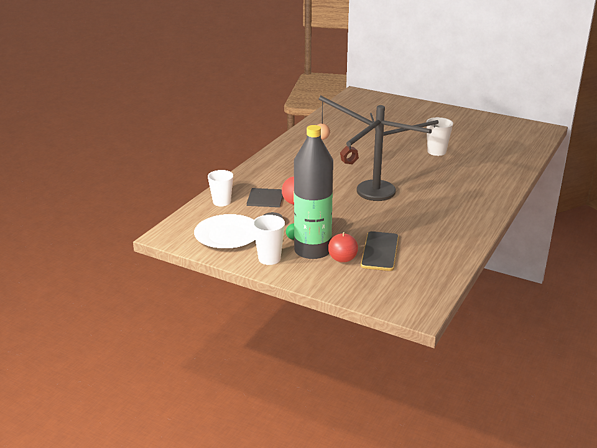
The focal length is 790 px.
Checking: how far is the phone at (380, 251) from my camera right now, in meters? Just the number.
1.85
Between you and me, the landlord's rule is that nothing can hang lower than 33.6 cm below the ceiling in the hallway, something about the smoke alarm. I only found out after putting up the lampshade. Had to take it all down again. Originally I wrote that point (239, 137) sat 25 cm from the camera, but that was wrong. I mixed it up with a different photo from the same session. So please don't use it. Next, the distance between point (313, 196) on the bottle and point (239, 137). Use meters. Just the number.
2.21
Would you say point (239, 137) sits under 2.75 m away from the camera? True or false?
false
